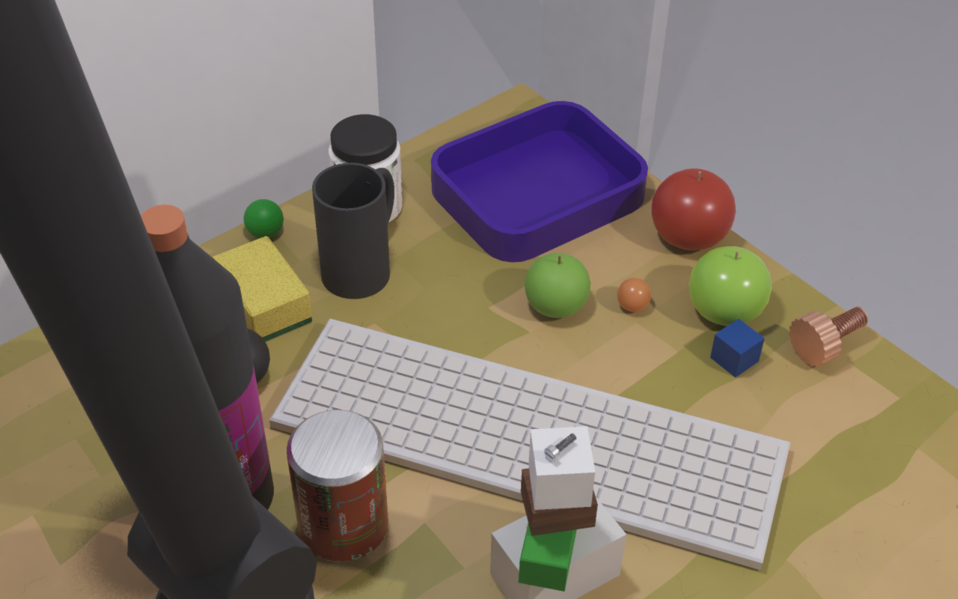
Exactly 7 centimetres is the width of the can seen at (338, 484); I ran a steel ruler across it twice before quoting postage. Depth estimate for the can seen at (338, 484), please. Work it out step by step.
True size = 7.0 cm (as stated)
Edge pixels: (292, 491), (385, 480)
Size in pixels = √((385 − 292)² + (491 − 480)²) = 94 px
Focal length ≈ 1310 px
Distance = focal length × true size / size in pixels = 1310 × 7.0 / 94 = 97.6 cm
